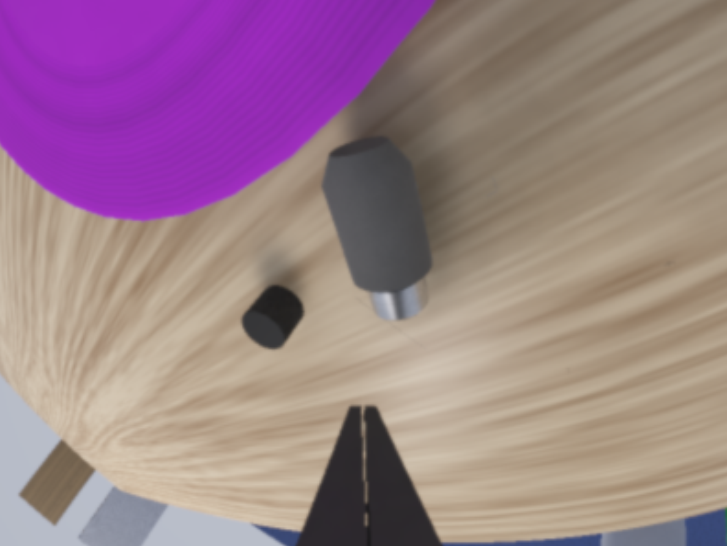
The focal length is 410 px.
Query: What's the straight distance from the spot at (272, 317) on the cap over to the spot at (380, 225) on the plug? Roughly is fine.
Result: 6 cm.
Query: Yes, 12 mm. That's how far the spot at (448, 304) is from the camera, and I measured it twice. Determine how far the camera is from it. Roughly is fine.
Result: About 12 cm, going by the photo. Is 12 mm a typo?
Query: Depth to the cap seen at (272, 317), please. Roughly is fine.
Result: 13 cm.
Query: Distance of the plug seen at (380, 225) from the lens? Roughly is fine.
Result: 9 cm.
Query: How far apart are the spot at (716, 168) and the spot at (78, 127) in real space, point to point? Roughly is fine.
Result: 20 cm.
